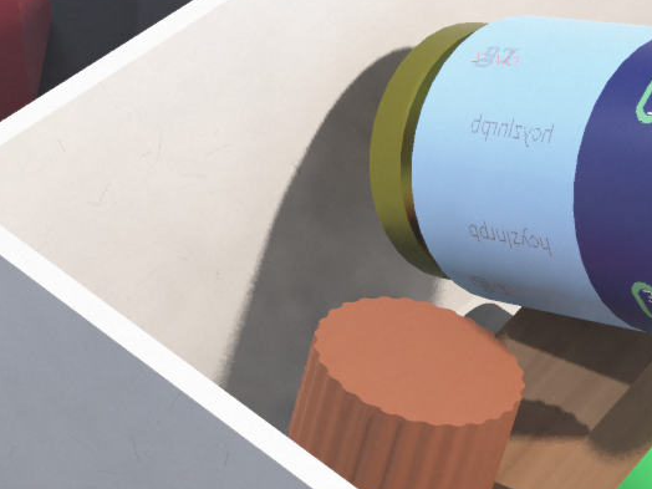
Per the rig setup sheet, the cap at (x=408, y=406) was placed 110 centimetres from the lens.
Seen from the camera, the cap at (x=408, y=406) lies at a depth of 110 centimetres.
